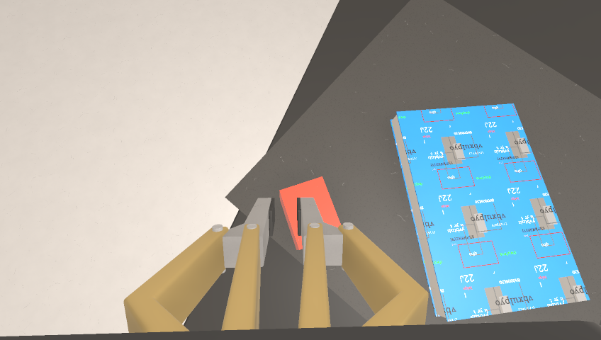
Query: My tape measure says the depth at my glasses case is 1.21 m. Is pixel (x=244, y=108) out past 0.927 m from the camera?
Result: yep
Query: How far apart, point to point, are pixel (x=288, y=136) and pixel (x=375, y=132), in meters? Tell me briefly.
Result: The 3D distance between pixel (x=288, y=136) and pixel (x=375, y=132) comes to 0.109 m.
